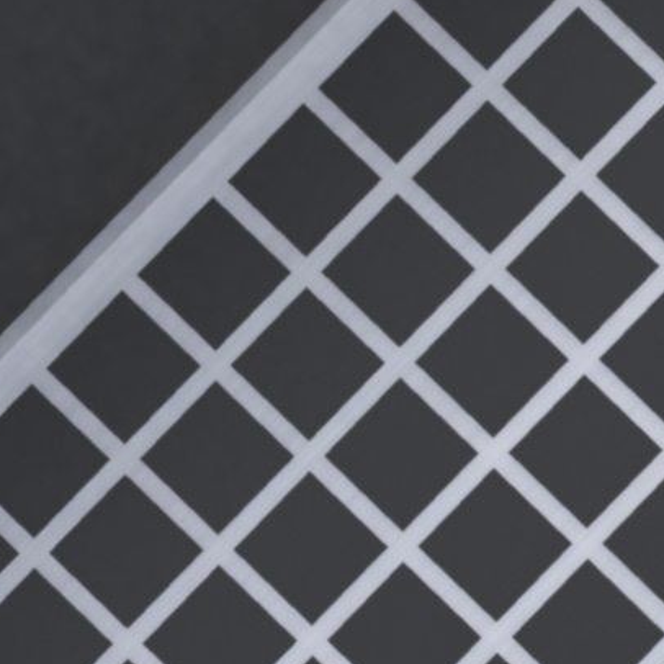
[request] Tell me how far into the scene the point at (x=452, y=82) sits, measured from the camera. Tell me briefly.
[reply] Around 664 mm.
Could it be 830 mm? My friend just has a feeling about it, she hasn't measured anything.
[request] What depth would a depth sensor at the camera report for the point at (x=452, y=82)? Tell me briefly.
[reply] The point at (x=452, y=82) sits about 664 mm away.
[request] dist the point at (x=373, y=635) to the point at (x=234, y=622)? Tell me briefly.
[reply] About 20 mm apart.
